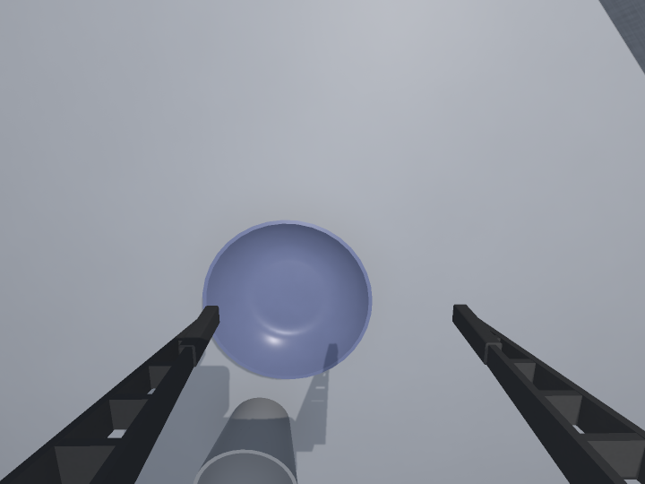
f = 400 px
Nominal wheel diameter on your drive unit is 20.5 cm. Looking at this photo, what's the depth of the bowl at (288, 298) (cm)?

35.4

